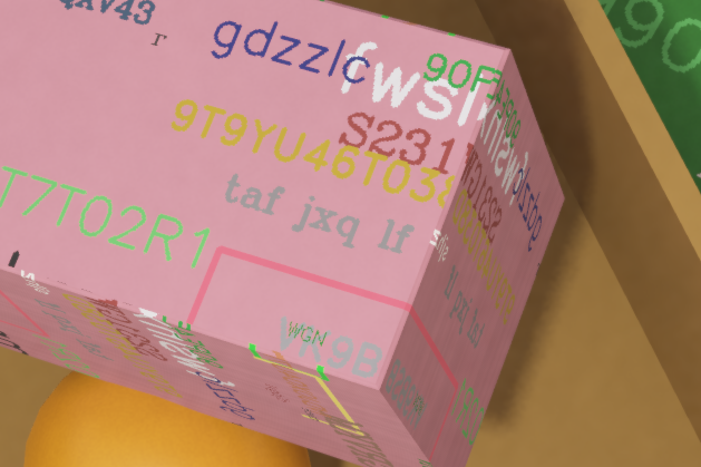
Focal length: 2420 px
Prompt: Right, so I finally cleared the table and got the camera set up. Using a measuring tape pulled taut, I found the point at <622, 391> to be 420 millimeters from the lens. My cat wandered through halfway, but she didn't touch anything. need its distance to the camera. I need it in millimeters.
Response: 420 millimeters

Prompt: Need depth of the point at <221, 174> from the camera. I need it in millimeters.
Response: 321 millimeters

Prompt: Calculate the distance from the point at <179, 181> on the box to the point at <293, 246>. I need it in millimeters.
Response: 19 millimeters

